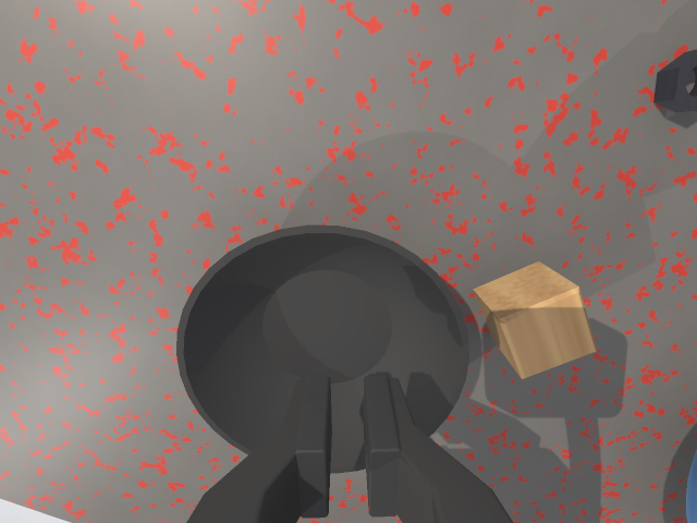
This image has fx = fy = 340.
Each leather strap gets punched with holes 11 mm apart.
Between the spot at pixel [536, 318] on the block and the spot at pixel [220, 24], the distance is 170 mm.
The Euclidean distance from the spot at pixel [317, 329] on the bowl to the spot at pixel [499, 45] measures 146 mm.
